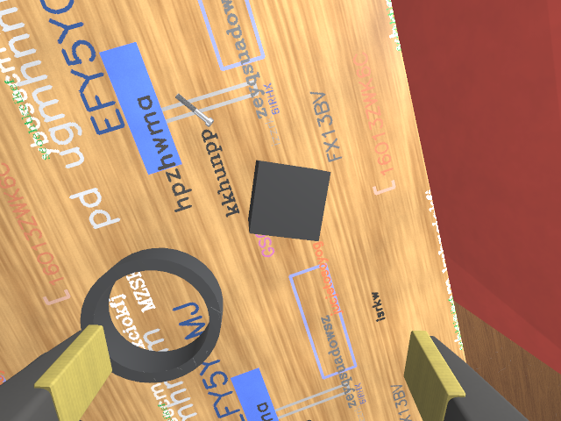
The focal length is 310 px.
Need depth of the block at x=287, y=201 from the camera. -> 18.6 centimeters
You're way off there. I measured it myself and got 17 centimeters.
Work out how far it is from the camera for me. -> 17 centimeters
